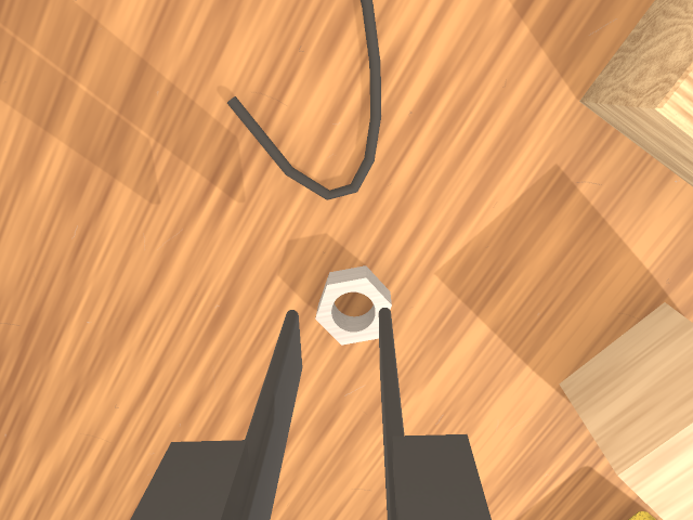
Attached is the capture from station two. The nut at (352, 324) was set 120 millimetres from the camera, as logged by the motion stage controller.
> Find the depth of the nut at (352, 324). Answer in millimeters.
120
